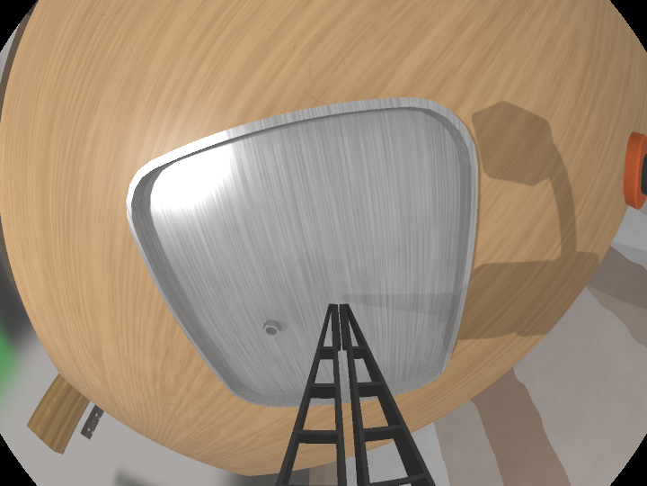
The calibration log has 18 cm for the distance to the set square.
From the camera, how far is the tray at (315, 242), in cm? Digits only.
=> 11.2
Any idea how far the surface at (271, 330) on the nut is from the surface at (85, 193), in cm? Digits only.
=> 16.3
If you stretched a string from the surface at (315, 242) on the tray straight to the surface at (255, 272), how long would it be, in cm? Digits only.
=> 3.6
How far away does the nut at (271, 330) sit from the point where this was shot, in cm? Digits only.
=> 13.5
